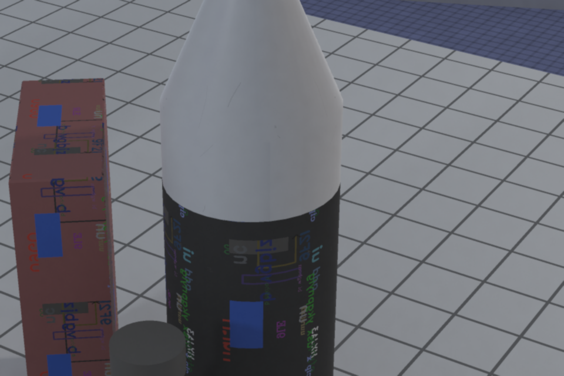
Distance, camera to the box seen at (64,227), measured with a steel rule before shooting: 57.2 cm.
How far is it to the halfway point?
That would be 28.6 cm.

